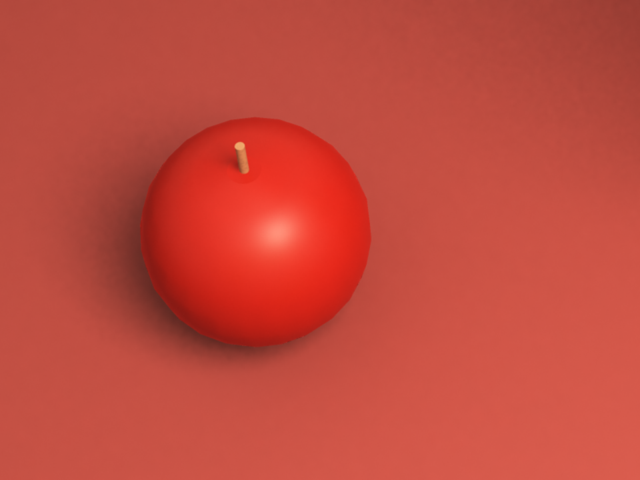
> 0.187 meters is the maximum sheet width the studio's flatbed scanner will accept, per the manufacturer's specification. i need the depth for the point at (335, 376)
0.518 meters
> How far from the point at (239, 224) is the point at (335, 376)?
0.059 meters
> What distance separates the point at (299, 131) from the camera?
0.503 meters
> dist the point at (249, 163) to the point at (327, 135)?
0.078 meters
